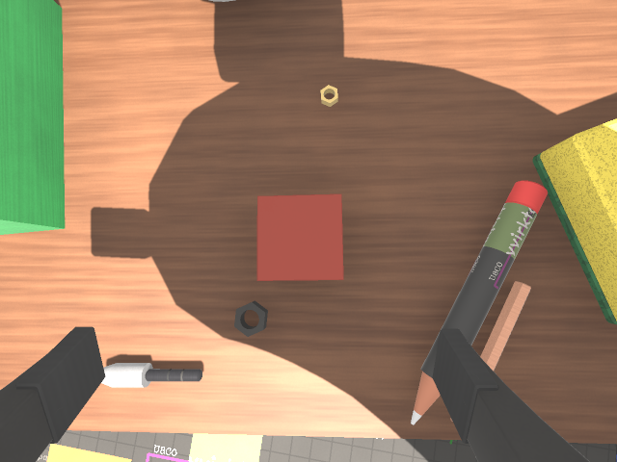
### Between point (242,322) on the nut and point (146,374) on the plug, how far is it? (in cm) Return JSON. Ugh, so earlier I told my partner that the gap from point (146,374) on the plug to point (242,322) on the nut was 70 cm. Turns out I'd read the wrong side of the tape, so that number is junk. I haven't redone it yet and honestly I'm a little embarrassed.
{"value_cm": 5.8}

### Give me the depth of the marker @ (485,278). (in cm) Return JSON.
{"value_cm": 17.4}

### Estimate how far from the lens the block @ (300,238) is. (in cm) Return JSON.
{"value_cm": 15.8}

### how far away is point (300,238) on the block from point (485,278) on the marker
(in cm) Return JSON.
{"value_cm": 9.6}

